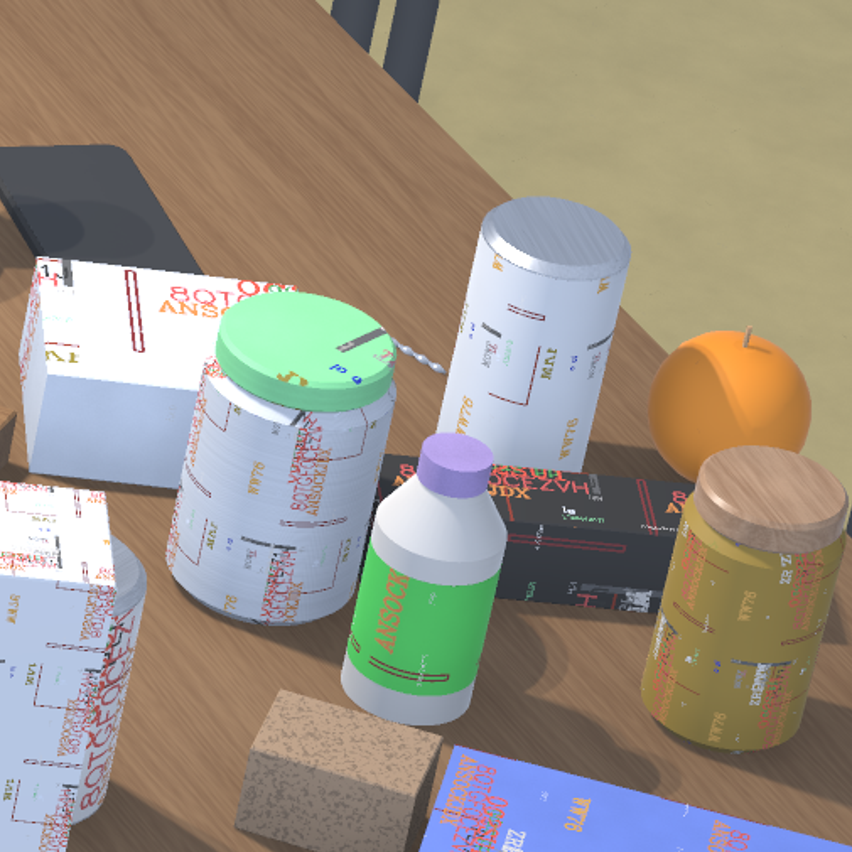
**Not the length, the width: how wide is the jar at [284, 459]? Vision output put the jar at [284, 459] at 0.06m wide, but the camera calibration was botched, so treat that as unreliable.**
0.08m.

